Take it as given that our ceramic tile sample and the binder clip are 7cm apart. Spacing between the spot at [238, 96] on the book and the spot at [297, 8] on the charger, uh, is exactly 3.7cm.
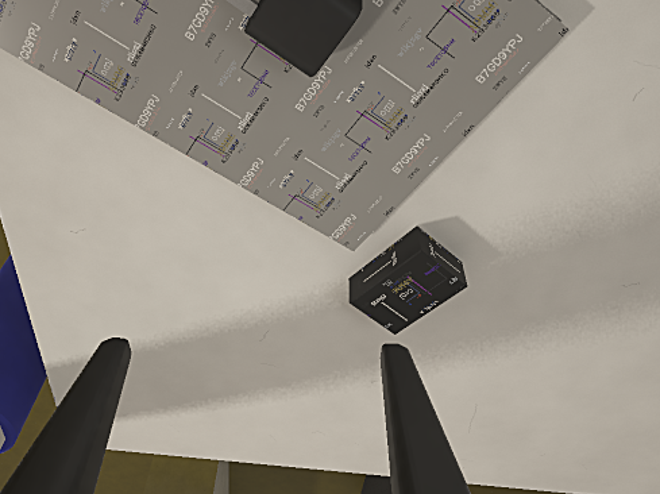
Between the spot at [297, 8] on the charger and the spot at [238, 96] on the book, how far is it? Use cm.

3.7

